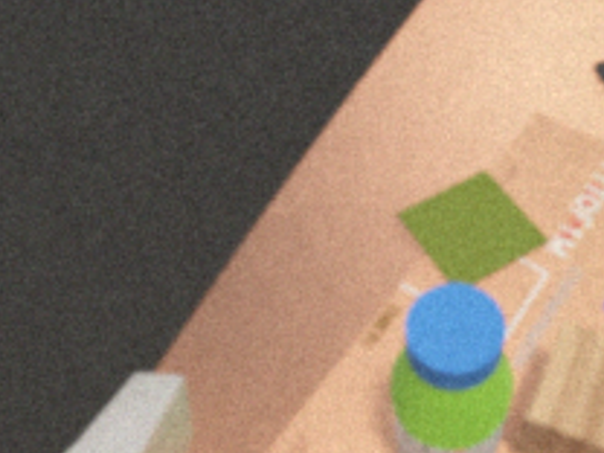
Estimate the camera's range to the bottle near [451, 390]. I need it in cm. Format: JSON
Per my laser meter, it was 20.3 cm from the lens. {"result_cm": 20.3}
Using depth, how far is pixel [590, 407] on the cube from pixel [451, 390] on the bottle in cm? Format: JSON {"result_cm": 8.9}
